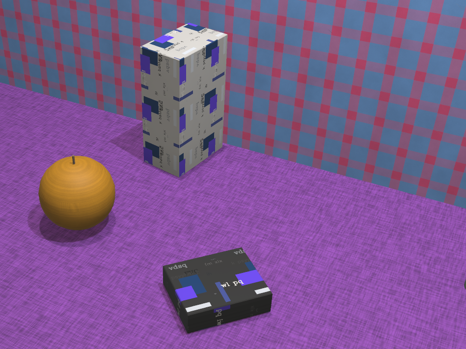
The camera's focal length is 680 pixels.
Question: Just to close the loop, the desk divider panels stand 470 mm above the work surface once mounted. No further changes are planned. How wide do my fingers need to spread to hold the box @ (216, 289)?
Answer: About 90 mm

